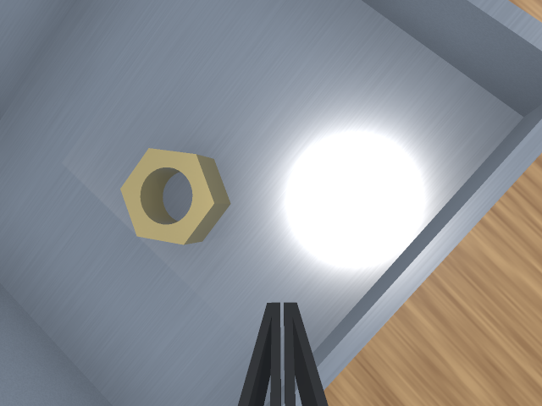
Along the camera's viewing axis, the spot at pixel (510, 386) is 19cm out.
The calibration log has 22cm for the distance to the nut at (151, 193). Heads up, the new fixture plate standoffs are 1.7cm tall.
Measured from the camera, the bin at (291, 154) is 21.5cm away.
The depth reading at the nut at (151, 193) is 22cm.
